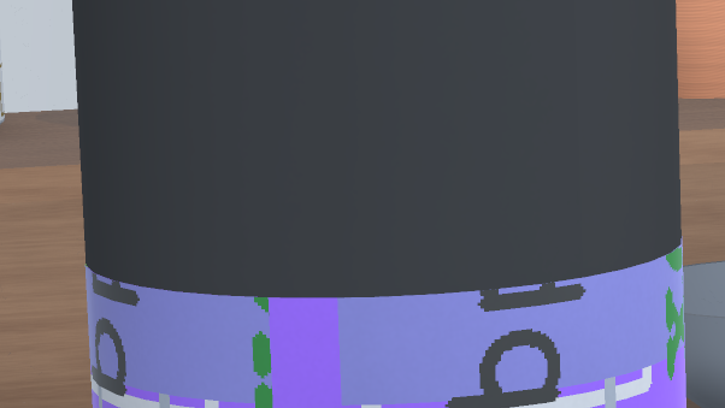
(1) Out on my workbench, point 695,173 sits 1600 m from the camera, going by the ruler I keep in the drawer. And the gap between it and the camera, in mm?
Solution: I think there's been a mix-up: it looks like 1565 millimetres, not 1600 m.
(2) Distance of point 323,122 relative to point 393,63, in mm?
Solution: 11 millimetres
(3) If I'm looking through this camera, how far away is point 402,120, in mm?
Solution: 388 millimetres
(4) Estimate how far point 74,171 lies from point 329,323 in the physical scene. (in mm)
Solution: 941 millimetres
